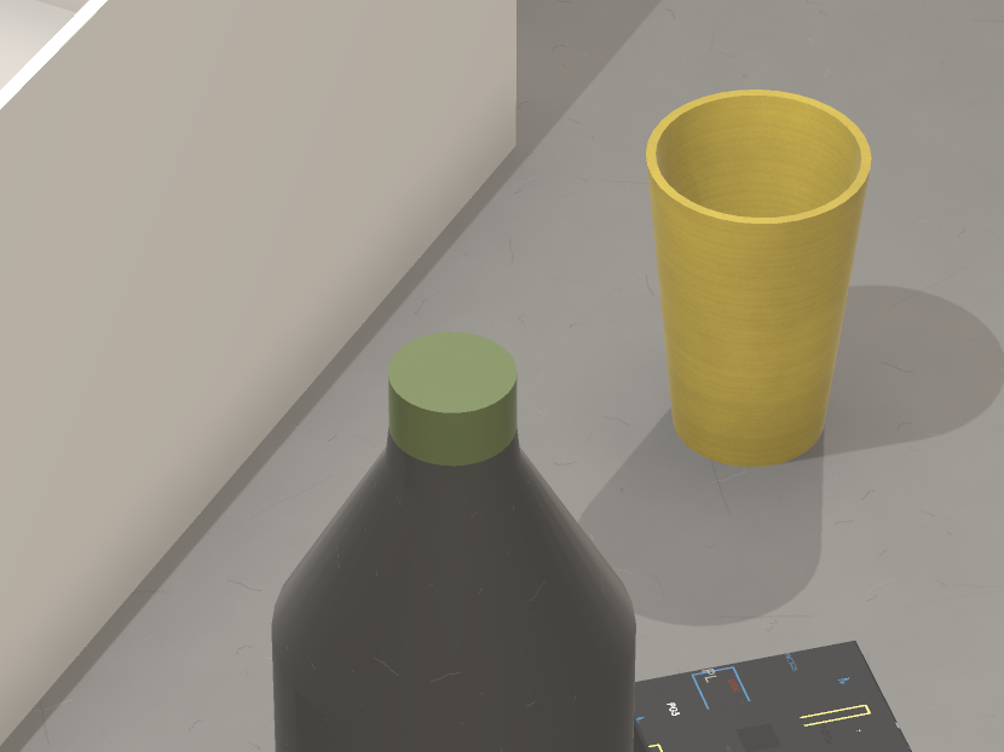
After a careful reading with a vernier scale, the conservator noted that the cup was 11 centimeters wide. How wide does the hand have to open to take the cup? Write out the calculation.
Actual span = 11.0 cm (as stated)
So the width is 11.0 cm.
